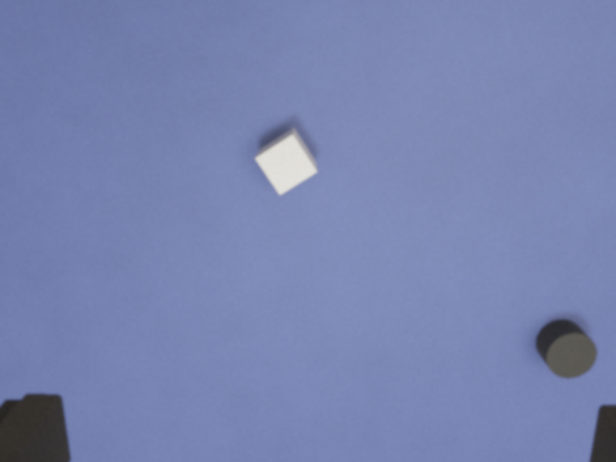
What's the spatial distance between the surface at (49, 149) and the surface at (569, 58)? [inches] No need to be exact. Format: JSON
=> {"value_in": 14}
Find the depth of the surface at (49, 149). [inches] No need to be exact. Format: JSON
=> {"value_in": 16}
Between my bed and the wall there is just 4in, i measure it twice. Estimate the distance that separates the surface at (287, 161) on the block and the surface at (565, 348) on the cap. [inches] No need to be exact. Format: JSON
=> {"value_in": 10}
